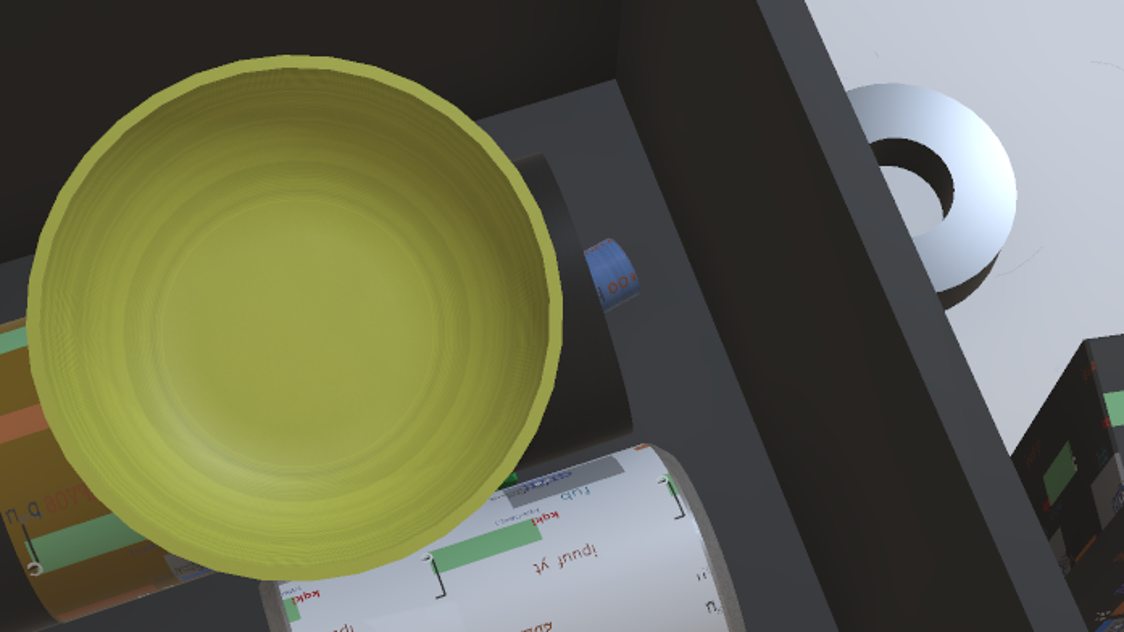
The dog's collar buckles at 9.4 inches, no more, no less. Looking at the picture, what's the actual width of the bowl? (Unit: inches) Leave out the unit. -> 4.7
